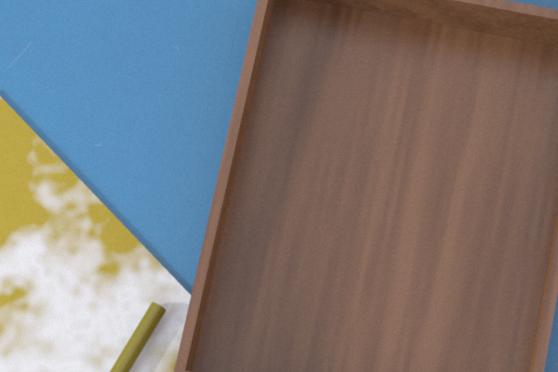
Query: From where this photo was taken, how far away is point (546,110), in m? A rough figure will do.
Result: About 0.91 m.
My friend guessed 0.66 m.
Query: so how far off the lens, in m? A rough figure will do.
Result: I'd estimate 0.91 m.
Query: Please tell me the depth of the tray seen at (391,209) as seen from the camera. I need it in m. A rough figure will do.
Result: I'd estimate 0.9 m.
